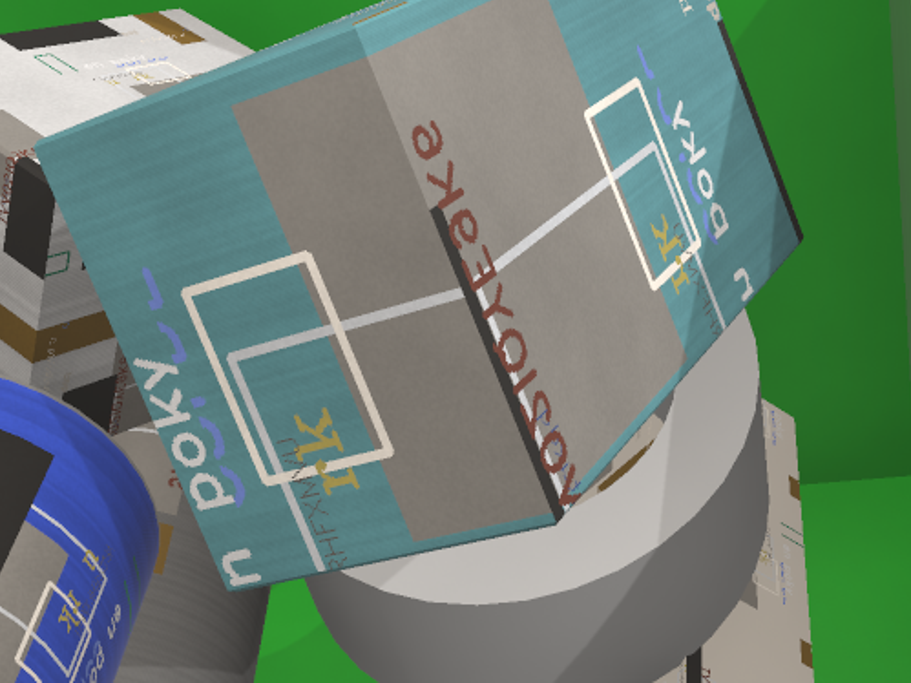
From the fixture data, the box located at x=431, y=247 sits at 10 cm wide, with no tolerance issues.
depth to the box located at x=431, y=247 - 32 cm
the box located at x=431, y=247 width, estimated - 10 cm
